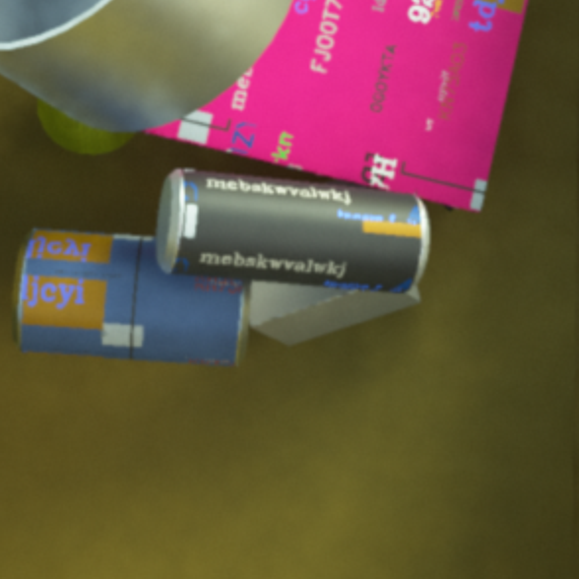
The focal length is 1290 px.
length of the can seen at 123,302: 120 mm
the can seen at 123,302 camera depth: 662 mm
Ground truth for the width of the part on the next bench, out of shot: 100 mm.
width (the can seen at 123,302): 65 mm
